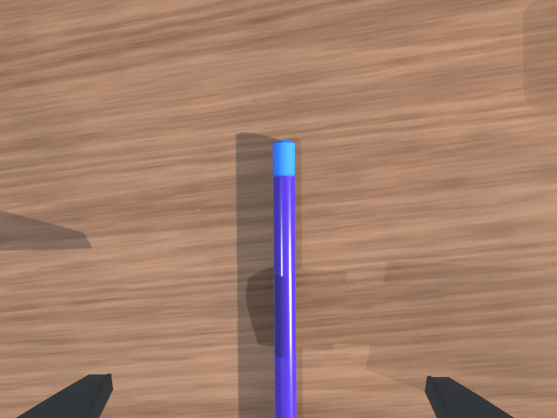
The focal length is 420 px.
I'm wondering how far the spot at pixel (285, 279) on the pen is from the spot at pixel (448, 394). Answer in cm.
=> 7.7 centimetres.
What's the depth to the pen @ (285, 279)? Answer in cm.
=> 16.8 centimetres.
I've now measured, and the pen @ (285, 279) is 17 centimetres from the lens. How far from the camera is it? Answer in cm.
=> 17 centimetres.
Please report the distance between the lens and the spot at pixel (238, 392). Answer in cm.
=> 18.3 centimetres.
